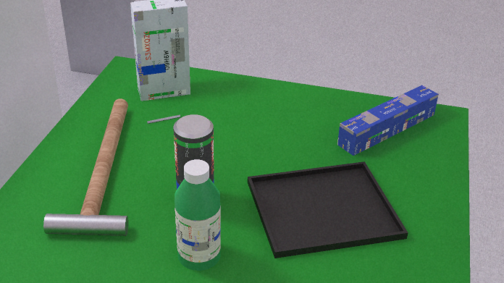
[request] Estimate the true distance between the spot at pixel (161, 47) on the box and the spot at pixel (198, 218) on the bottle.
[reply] 41 centimeters
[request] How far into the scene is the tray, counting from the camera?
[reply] 92.6 centimeters
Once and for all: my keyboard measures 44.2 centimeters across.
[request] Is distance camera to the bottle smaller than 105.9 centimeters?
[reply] yes
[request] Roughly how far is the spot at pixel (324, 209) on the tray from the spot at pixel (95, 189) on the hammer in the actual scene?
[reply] 32.3 centimeters
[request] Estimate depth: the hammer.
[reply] 93.5 centimeters
